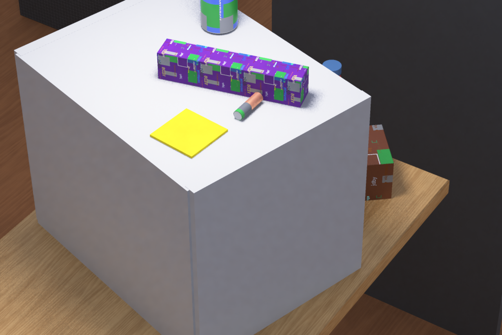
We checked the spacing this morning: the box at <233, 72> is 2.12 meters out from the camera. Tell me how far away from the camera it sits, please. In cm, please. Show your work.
Distance from the camera ~ 212.0 cm (your figure)
So the depth is 212.0 cm.
